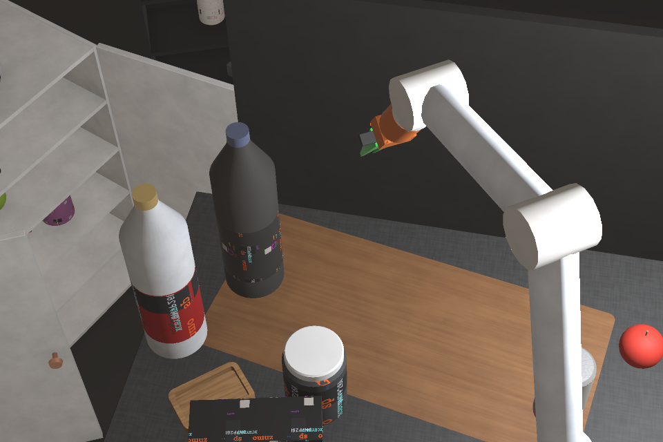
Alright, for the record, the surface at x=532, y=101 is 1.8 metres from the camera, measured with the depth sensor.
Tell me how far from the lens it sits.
1.8 metres
